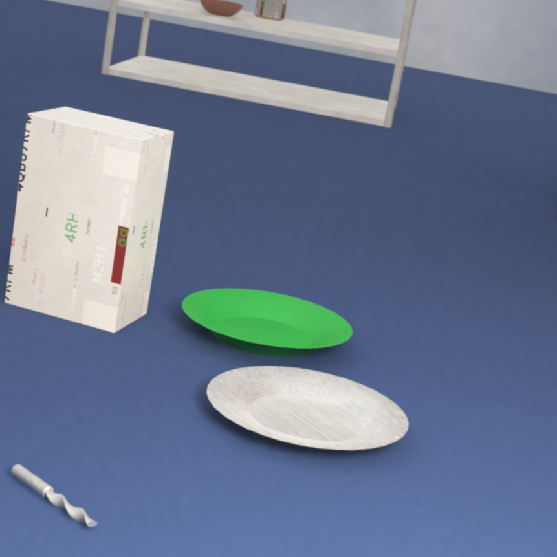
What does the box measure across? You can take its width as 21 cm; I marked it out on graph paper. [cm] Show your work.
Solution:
True span ≈ 21.0 cm (from the question)
Answer: 21.0 cm
